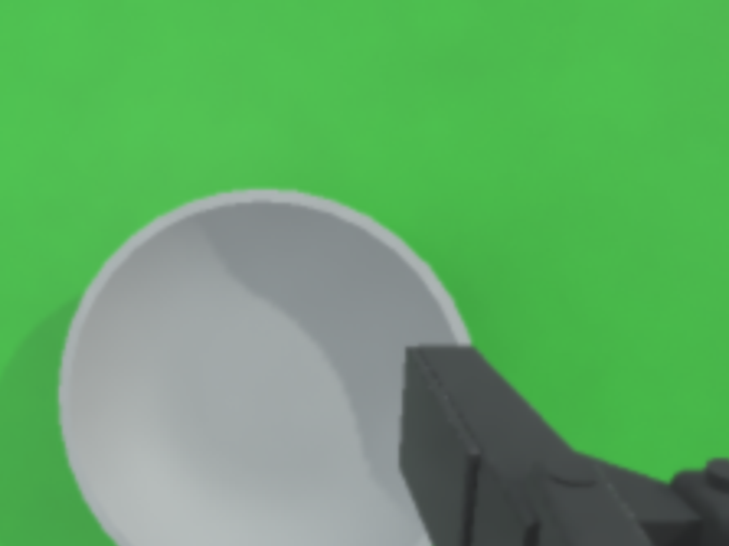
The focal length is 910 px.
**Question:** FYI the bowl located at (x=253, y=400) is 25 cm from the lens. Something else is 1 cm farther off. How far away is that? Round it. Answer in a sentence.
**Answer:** That would be 26 cm.

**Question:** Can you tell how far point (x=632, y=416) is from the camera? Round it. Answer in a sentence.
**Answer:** The distance between the lens and point (x=632, y=416) is 25 cm.

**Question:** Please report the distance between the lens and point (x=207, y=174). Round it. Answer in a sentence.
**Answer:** The depth of point (x=207, y=174) is 25 cm.

